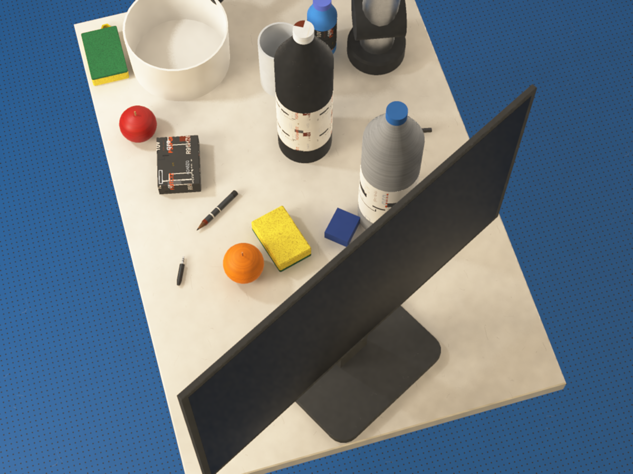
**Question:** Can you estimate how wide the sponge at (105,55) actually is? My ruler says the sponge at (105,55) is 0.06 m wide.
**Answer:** 0.06 m

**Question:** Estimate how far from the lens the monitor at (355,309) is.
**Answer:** about 1.61 m

